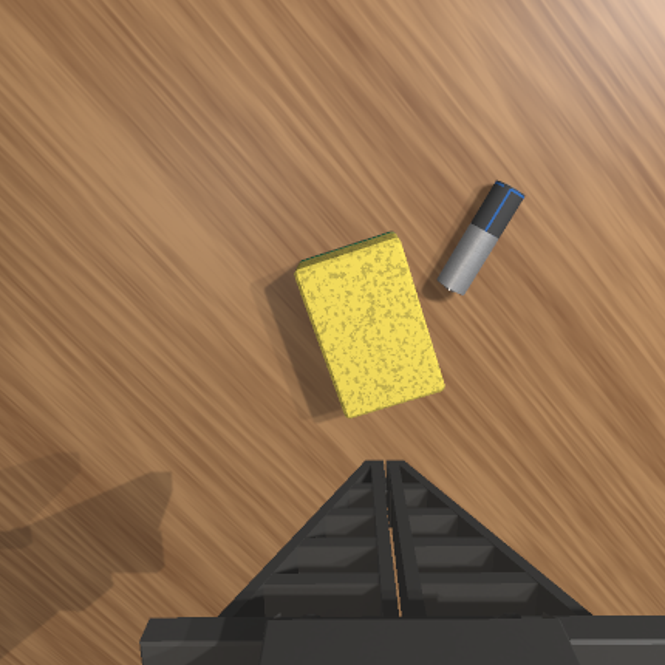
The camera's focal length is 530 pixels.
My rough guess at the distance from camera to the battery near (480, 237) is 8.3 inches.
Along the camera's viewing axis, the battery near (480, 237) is 11.3 inches out.
